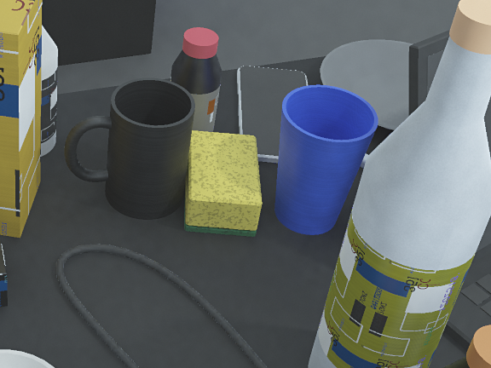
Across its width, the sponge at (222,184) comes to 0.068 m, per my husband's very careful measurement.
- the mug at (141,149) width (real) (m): 0.109
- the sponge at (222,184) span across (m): 0.068
